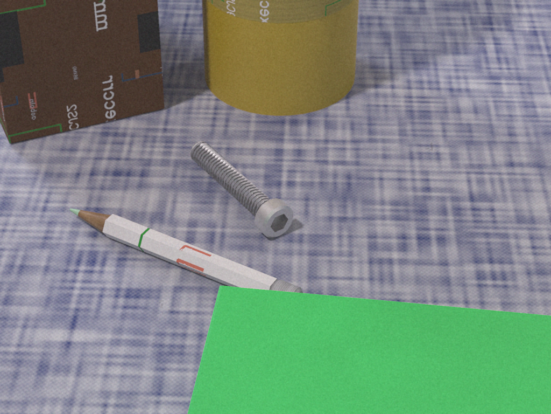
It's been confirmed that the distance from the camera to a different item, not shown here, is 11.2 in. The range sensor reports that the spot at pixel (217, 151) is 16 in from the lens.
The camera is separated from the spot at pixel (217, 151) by 16 in.
